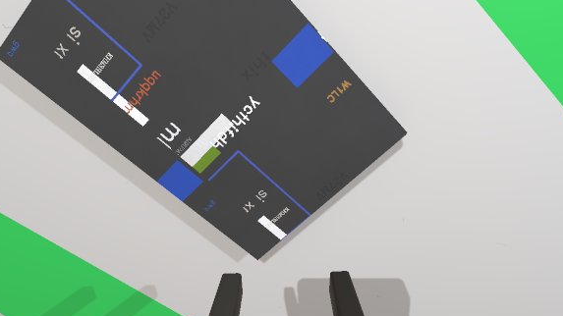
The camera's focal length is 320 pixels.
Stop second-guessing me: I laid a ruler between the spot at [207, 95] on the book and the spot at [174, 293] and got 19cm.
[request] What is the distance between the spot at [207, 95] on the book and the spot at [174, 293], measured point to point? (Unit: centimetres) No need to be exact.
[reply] 19
